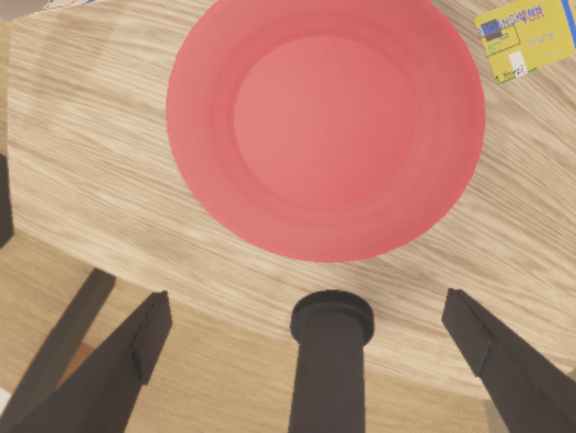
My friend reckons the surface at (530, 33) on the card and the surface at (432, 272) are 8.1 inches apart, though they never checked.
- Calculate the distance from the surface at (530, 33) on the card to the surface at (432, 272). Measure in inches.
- ~9.1 inches
